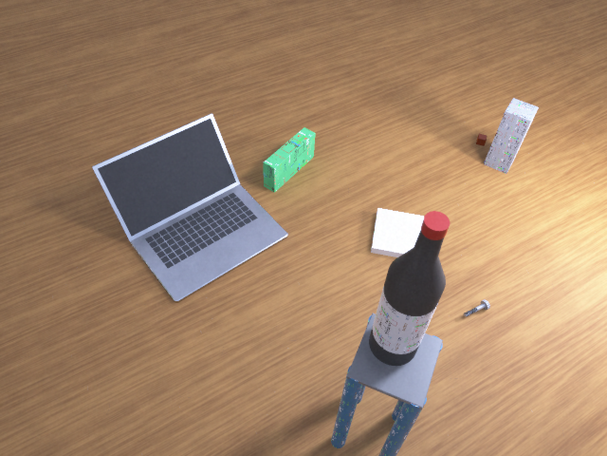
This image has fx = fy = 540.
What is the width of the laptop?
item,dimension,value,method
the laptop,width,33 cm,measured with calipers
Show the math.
True span = 33.0 cm (from the question)
No estimate is needed, so the answer is 33.0 cm.
